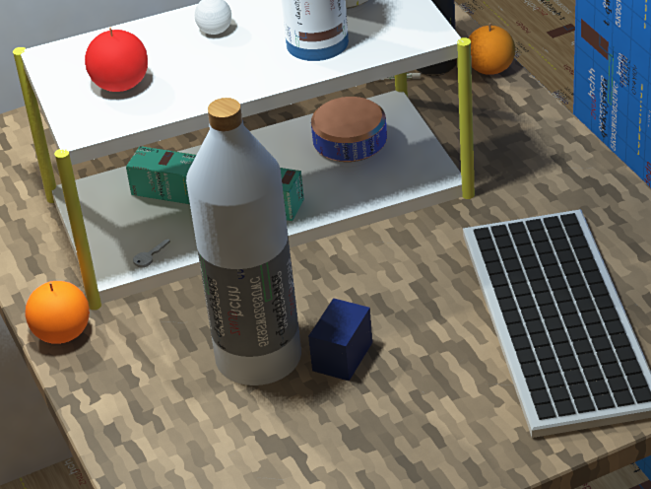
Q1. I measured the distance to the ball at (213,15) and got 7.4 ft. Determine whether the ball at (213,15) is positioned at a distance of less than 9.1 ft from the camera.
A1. yes

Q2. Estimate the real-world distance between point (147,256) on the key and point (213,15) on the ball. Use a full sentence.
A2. Measured point to point, point (147,256) on the key and point (213,15) on the ball are 1.1 ft apart.

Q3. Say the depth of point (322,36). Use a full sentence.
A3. The scene depth at point (322,36) is 7.2 ft.

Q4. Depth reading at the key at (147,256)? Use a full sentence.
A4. The z-distance from the camera to the key at (147,256) is 7.6 ft.

